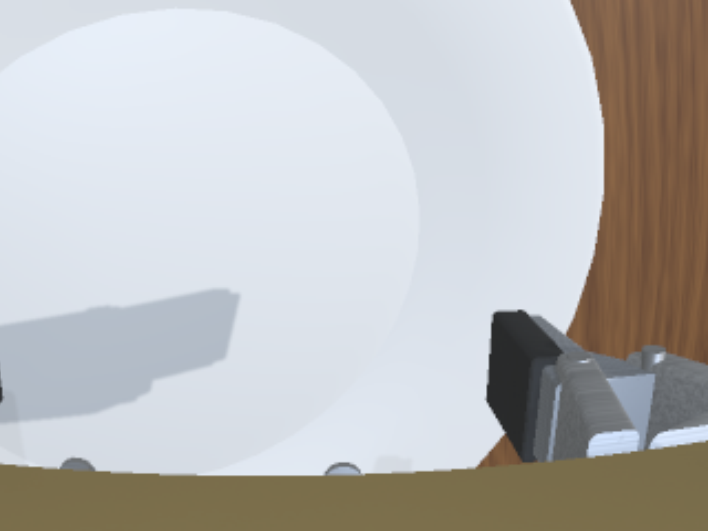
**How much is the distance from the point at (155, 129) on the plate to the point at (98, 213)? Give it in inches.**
roughly 1 in

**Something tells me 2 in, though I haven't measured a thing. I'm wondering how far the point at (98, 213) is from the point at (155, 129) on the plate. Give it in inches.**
roughly 1 in

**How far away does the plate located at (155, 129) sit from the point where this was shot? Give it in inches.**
roughly 7 in

